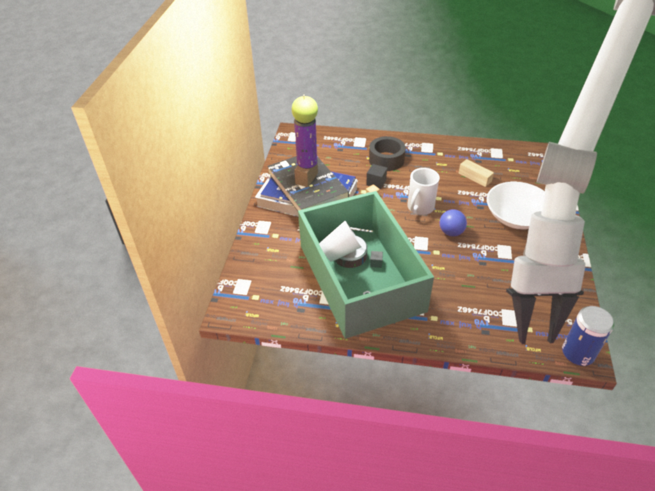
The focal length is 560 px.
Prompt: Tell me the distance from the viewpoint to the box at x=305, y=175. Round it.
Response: Around 57 inches.

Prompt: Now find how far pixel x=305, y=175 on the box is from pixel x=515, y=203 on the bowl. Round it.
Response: About 22 inches apart.

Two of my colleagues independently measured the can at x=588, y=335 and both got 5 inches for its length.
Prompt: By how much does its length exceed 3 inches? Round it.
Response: It works out to 2 inches.

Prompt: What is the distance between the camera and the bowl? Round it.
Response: That's 58 inches.

